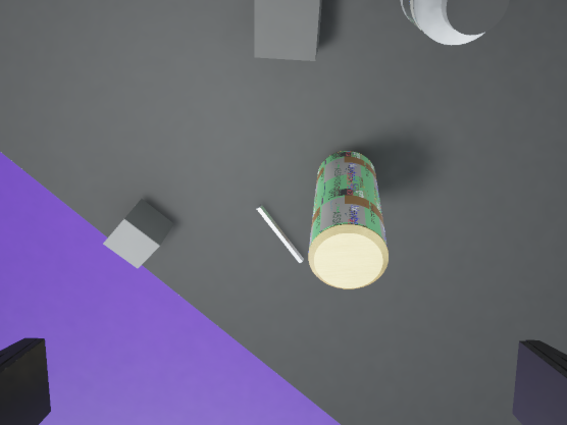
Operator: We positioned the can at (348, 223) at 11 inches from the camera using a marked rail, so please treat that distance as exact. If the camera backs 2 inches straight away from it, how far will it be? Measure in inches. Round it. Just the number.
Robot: 13
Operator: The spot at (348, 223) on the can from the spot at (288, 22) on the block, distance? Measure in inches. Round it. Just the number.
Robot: 6
